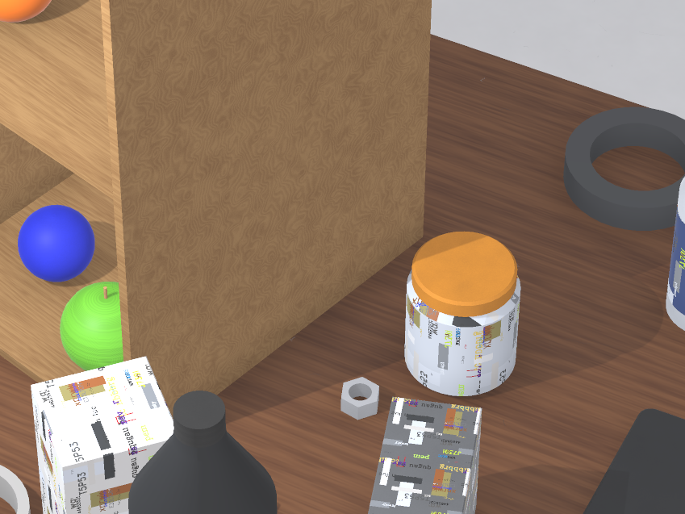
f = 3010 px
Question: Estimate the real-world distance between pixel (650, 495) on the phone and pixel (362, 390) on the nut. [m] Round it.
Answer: 0.2m

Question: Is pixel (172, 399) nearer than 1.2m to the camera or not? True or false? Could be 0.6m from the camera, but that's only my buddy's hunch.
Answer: false

